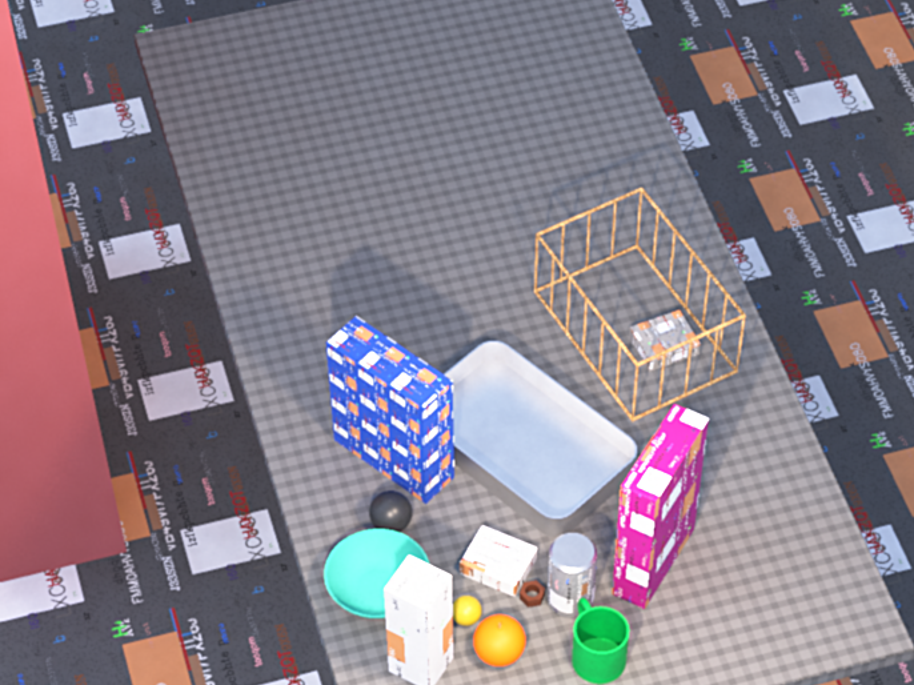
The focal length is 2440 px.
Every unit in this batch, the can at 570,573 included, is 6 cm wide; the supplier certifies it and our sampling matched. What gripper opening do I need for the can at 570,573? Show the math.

Real span ~ 6.0 cm (as stated)
No estimate is needed, so the answer is 6.0 cm.
